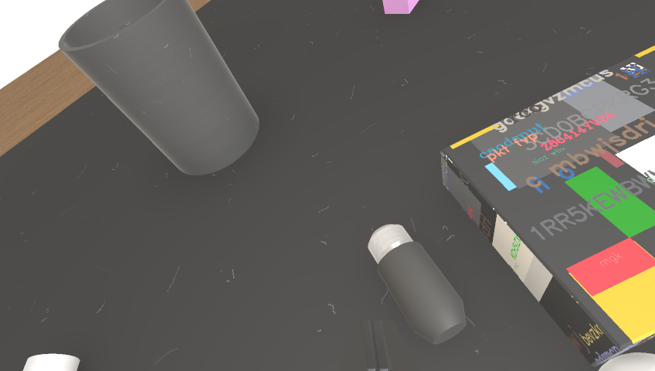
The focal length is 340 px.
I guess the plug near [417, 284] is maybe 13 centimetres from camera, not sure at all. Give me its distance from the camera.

Somewhere near 12.6 centimetres.

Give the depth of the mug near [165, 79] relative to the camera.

18 centimetres from the camera.

